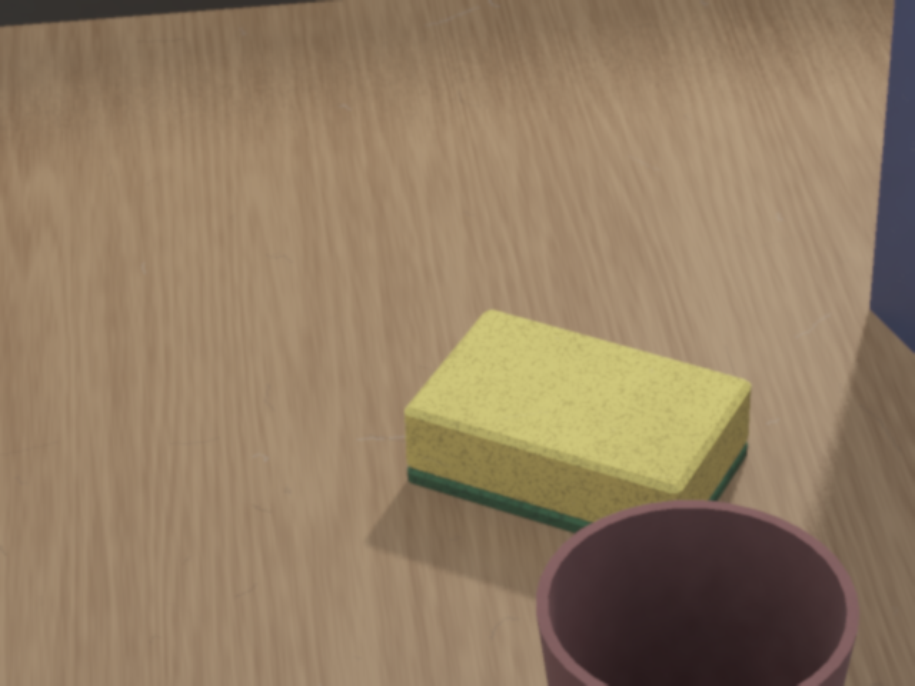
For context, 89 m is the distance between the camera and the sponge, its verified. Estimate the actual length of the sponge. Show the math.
89 m can't be right, so I'll go by the picture.
Depth: about 88.7 cm
Edge pixels: (420, 390), (732, 476)
Size in the image = sqrt((732 - 420)^2 + (476 - 390)^2) = 324 px
Focal length: about 2810 px
True size = depth * size in the image / focal length = 88.7 * 324 / 2810 = 10.2 cm
